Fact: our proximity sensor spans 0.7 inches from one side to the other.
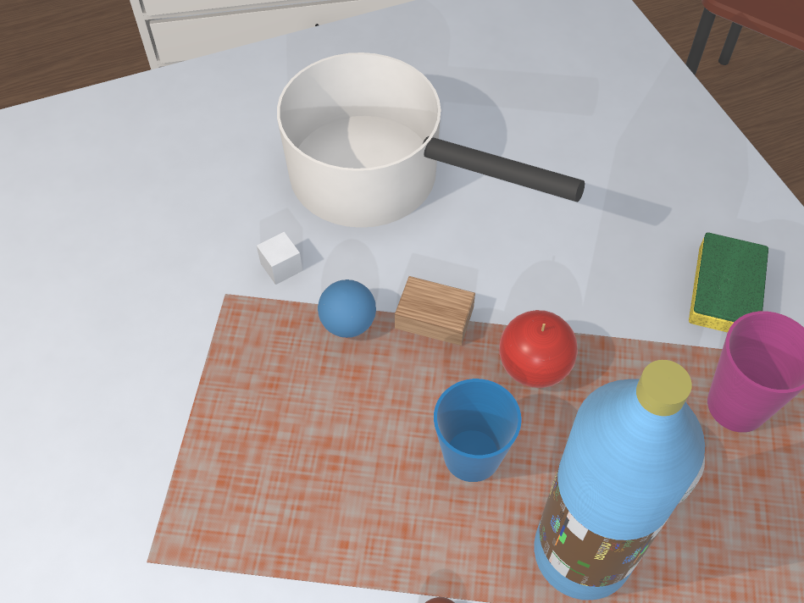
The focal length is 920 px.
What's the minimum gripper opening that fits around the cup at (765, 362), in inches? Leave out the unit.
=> 3.2
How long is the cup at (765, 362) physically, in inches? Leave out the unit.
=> 4.6
